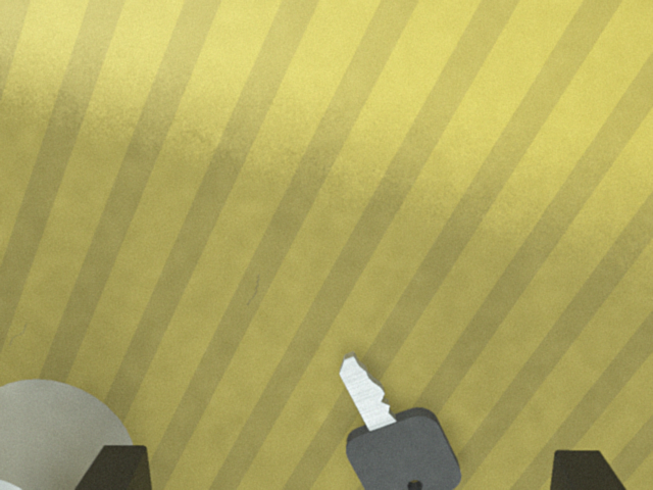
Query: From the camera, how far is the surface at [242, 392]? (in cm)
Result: About 15.2 cm.
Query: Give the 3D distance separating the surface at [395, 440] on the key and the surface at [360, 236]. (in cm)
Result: About 5.3 cm.
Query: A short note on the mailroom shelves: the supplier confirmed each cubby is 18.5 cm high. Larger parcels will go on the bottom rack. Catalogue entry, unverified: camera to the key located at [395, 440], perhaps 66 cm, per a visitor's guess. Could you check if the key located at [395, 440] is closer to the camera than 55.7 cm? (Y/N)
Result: Y.
